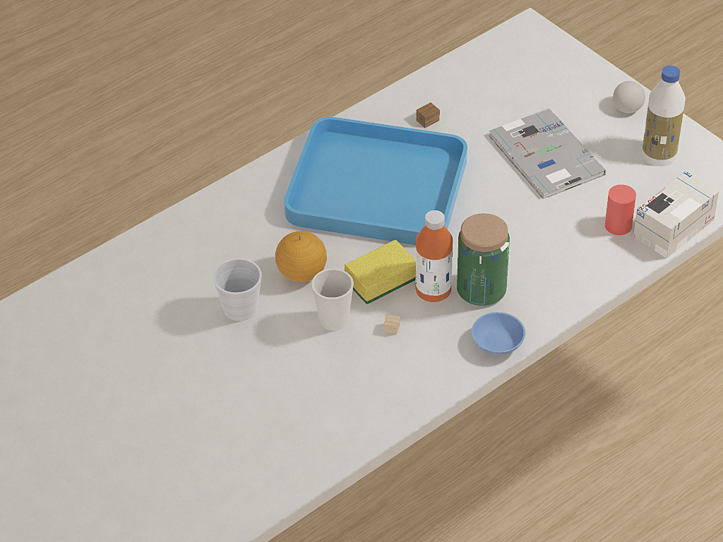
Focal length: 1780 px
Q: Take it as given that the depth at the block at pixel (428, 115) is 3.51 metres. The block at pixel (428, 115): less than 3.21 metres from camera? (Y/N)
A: N
